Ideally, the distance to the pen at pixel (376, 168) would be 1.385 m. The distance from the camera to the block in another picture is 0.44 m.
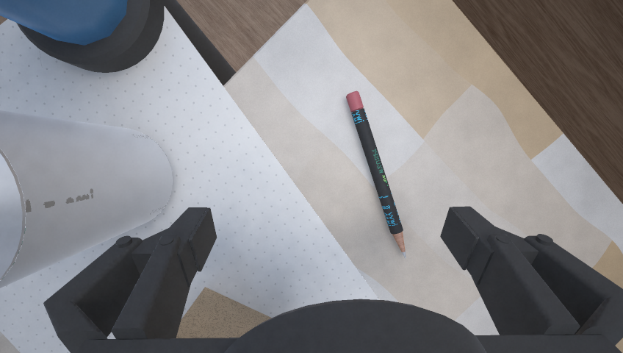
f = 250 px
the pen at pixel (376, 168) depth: 0.188 m.
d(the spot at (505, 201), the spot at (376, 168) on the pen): 0.113 m.
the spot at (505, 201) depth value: 0.204 m.
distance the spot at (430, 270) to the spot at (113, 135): 0.243 m.
